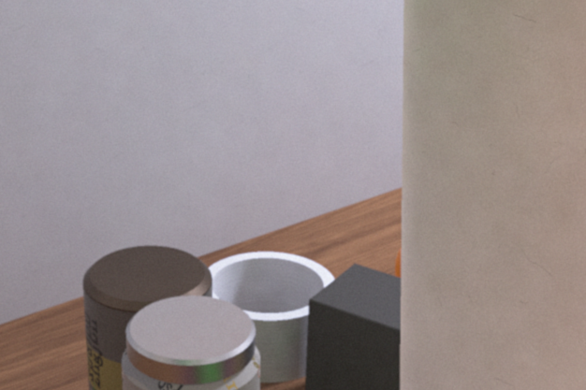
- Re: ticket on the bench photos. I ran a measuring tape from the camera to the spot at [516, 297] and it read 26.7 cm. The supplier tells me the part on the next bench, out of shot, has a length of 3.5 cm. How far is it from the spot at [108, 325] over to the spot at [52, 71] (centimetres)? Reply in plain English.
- 17.4 cm
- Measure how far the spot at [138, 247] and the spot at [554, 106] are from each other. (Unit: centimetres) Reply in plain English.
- It comes to 36 cm.
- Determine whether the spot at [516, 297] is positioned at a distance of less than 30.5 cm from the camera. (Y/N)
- Y
